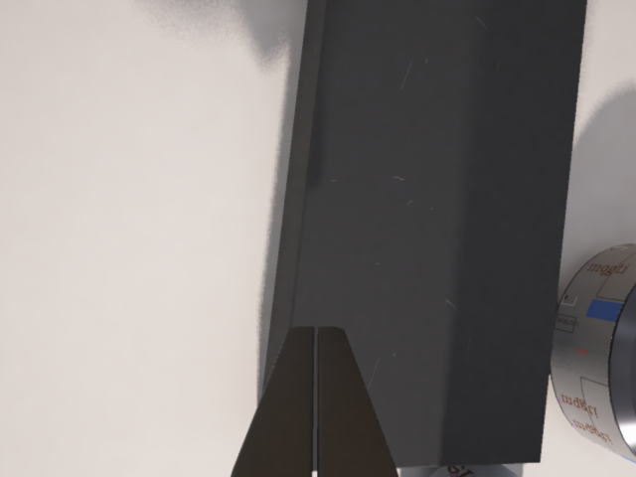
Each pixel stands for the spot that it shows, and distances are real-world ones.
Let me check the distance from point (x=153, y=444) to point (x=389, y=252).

About 91 mm.

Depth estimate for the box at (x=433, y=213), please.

About 152 mm.

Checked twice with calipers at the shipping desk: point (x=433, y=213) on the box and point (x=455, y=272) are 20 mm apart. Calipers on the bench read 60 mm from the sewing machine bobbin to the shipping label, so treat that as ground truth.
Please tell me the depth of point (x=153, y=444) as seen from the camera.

About 146 mm.

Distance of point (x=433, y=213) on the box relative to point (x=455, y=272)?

20 mm.

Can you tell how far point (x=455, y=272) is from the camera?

About 153 mm.

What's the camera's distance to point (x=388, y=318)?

About 146 mm.

